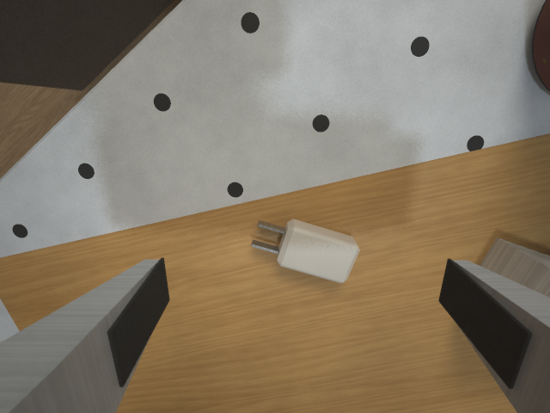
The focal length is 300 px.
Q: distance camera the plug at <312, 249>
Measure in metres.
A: The plug at <312, 249> sits about 0.164 m away.
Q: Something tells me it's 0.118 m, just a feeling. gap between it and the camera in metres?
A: 0.164 m.
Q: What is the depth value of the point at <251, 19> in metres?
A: Its depth is about 0.146 m.
